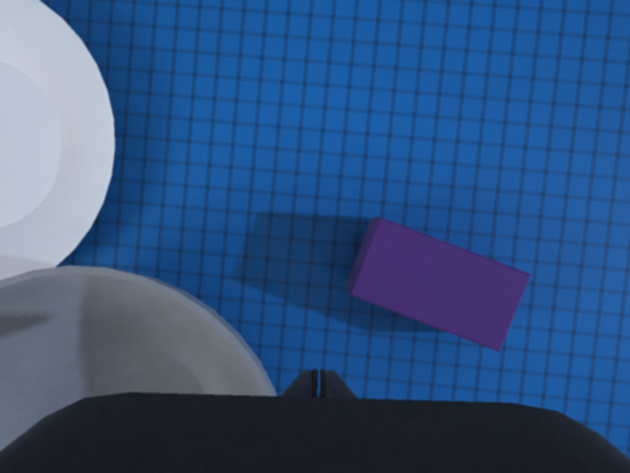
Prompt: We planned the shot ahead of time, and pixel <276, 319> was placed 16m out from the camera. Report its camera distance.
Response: 16m can't be right. It looks like about 0.215m.

